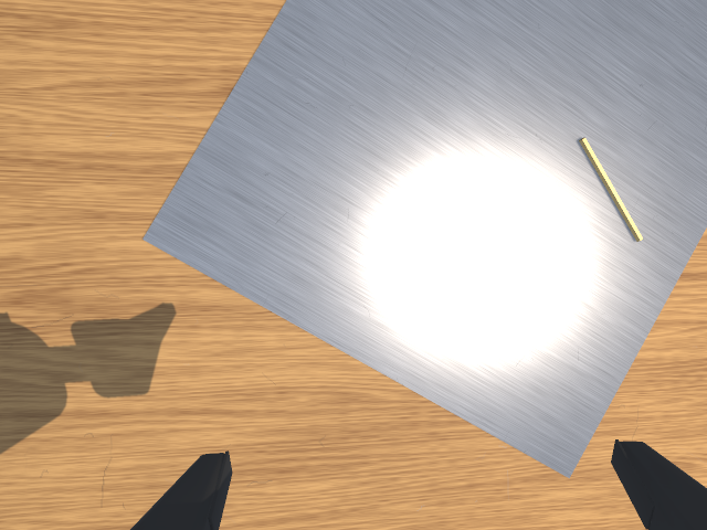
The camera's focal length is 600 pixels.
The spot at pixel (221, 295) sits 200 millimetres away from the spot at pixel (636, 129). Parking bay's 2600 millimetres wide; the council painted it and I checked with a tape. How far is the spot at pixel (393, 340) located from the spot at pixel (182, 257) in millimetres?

about 95 millimetres

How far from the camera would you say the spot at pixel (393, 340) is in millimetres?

about 256 millimetres

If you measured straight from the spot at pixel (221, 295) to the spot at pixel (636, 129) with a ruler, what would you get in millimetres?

200 millimetres

